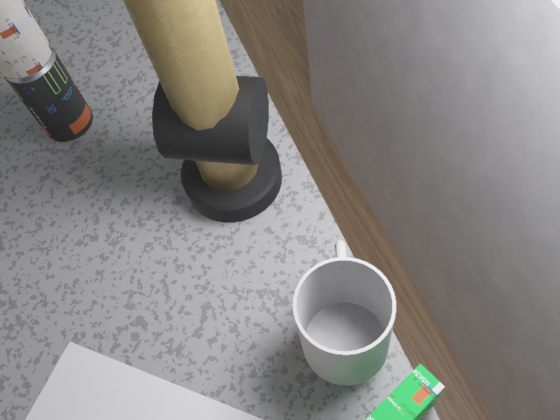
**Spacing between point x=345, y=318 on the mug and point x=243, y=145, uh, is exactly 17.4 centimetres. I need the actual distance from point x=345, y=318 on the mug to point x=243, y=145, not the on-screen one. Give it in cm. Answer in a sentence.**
It comes to 17.4 cm.

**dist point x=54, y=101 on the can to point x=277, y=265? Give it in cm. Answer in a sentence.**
It comes to 28.4 cm.

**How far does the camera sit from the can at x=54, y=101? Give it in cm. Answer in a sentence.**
The depth is 57.9 cm.

